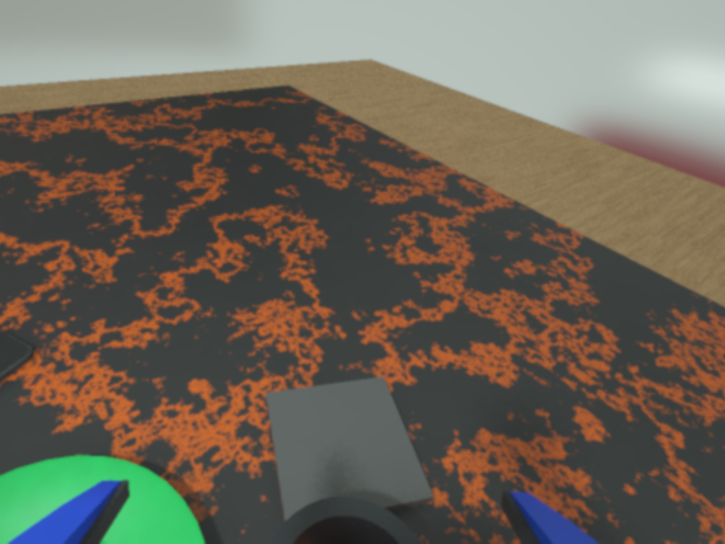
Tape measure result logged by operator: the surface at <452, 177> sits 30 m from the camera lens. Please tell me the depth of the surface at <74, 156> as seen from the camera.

24.4 inches

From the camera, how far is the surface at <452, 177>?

30 m can't be right. It looks like about 29.7 inches.

